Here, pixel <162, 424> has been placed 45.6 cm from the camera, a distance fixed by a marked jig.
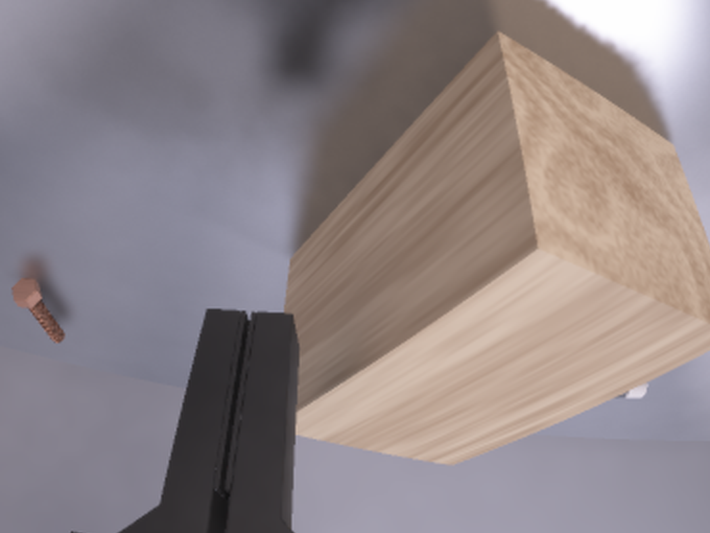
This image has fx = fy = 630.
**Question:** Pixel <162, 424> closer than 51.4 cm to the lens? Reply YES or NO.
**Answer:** YES

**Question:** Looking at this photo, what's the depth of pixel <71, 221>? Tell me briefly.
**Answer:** The depth of pixel <71, 221> is 12.9 cm.

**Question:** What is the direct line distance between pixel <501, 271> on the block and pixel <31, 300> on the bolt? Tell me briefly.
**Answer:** Straight-line distance, pixel <501, 271> on the block to pixel <31, 300> on the bolt: 13 cm.

